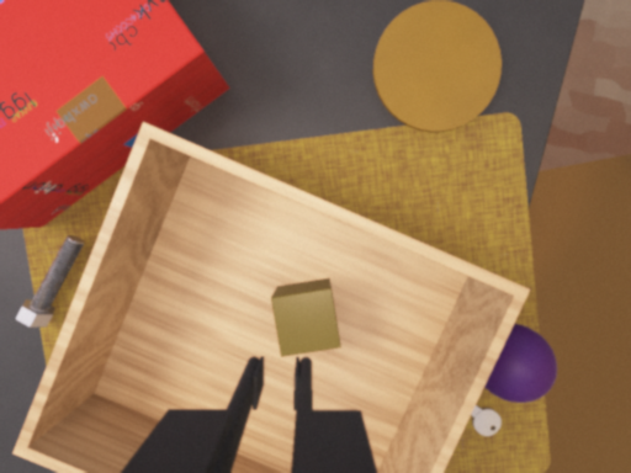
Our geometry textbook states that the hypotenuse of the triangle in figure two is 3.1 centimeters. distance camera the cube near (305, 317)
23.3 centimeters
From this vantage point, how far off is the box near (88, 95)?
20.5 centimeters
